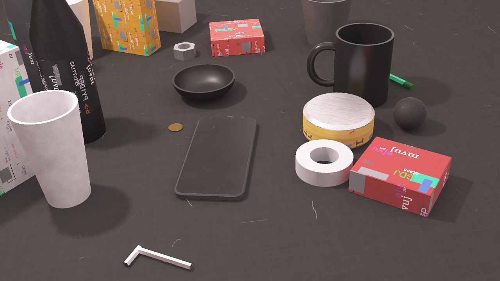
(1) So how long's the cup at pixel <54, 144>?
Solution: approximately 12.2 centimeters
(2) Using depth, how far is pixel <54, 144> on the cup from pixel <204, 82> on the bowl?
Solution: approximately 30.2 centimeters
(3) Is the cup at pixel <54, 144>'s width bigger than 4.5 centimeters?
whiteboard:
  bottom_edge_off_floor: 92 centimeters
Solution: yes
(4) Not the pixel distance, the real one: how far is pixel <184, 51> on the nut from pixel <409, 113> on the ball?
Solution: approximately 37.4 centimeters
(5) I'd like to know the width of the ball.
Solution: approximately 3.9 centimeters
